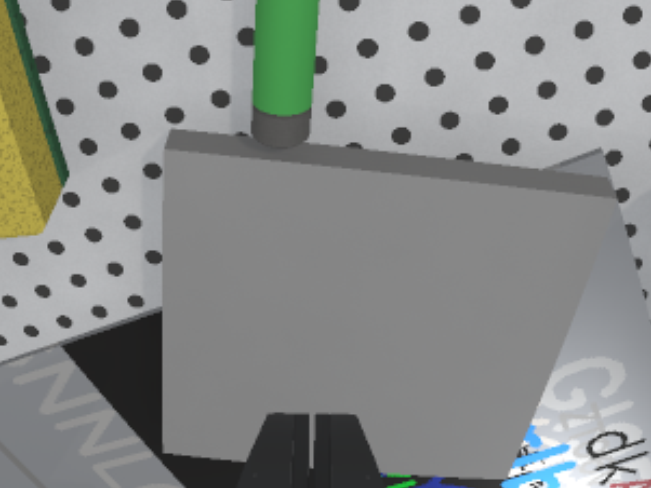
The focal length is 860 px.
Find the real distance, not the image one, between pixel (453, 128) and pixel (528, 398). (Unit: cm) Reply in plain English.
Looks like 9 centimetres.
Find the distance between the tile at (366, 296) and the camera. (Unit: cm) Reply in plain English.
22 centimetres.
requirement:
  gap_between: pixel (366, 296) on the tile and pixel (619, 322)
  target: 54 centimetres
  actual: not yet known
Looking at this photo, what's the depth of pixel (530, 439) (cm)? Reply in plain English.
Maybe 26 centimetres.
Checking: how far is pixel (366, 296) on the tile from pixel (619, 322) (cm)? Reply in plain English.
I'd say 8 centimetres.
